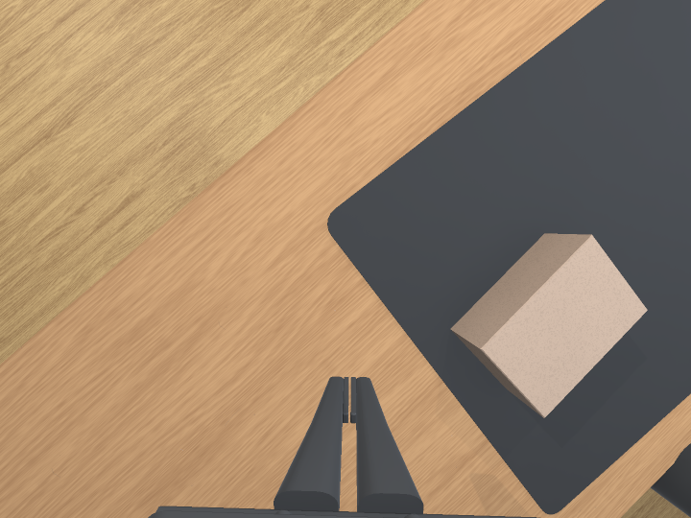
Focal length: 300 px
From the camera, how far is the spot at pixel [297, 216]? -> About 22.5 centimeters
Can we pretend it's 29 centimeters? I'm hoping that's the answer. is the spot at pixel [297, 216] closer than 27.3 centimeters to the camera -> Yes
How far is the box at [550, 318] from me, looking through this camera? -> About 21.5 centimeters
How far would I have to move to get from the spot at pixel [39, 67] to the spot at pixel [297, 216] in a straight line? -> About 111.8 centimeters
